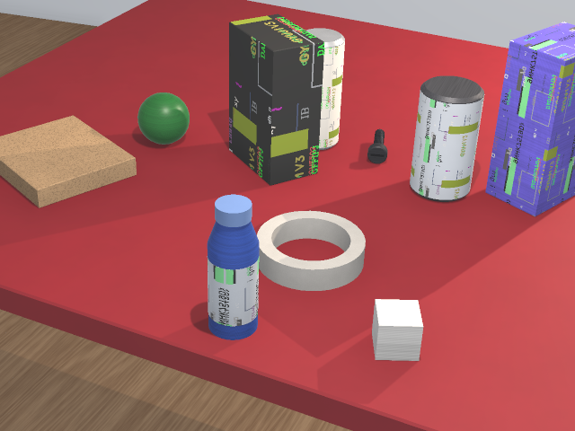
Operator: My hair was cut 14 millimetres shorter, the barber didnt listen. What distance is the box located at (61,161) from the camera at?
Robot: 1023 millimetres
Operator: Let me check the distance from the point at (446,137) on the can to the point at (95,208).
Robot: 371 millimetres
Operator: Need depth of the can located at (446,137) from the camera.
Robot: 975 millimetres
